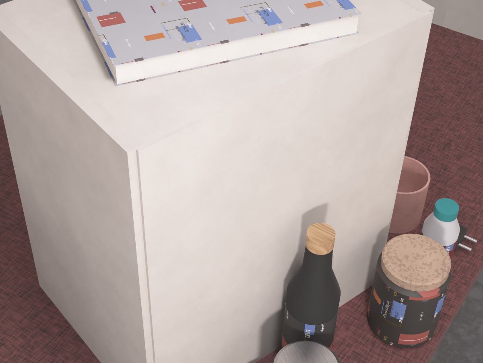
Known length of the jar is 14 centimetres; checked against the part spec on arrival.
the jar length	14 centimetres
